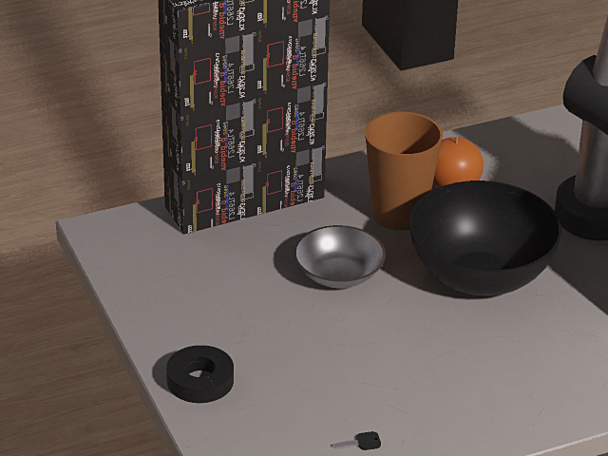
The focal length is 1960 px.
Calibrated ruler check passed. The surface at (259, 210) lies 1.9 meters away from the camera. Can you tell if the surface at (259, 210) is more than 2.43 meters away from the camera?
No
